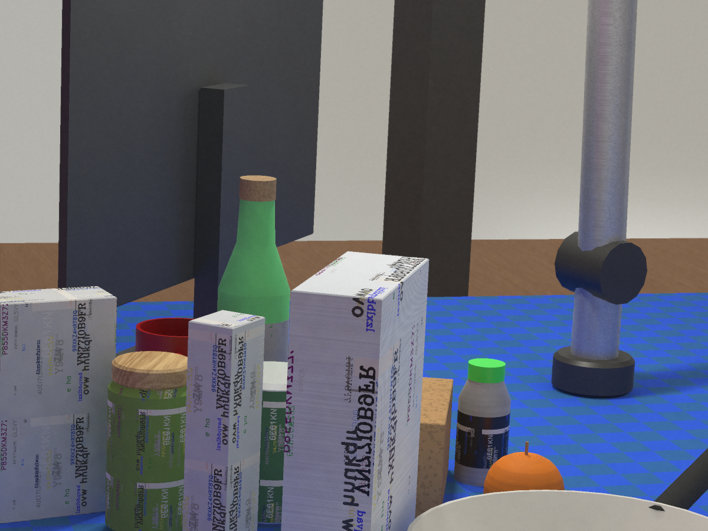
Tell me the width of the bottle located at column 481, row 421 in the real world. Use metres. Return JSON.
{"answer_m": 0.04}
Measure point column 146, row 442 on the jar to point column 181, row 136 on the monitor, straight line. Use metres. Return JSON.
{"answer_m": 0.47}
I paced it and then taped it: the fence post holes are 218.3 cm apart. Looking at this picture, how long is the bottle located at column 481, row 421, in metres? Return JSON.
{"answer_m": 0.1}
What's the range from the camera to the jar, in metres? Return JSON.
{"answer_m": 1.32}
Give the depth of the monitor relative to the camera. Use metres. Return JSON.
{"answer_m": 1.71}
